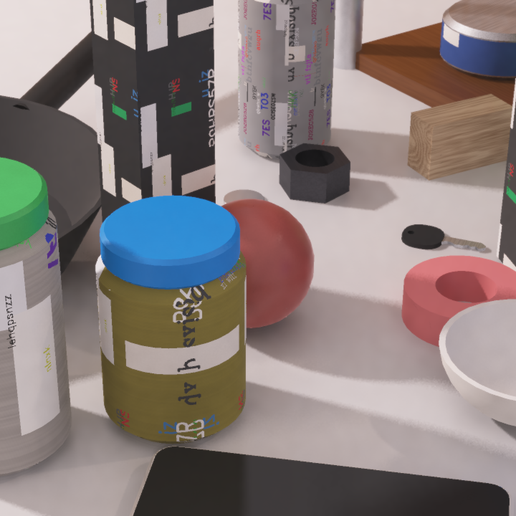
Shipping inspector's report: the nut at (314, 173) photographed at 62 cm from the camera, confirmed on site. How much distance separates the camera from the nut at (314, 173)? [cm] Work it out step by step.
Depth = 62.0 cm (from the question)
There's nothing to calculate: the depth is 62.0 cm.
